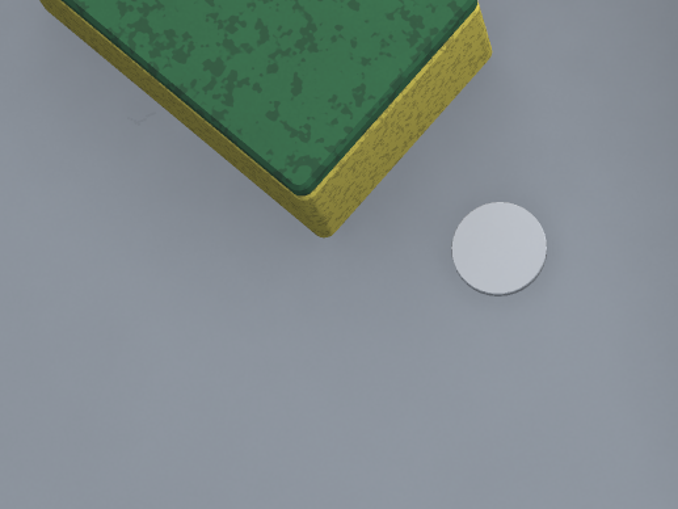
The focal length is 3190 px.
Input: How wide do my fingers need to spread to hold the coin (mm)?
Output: 21 millimetres
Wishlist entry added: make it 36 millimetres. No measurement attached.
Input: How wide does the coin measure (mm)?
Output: 21 millimetres
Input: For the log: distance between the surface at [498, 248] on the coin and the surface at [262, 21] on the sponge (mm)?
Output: 72 millimetres
